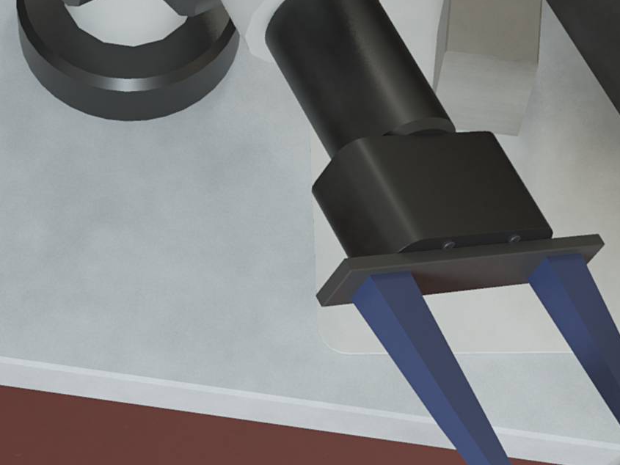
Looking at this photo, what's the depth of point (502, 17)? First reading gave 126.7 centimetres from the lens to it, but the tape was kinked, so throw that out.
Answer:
100.8 centimetres.
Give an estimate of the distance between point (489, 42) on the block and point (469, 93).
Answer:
3.3 centimetres.
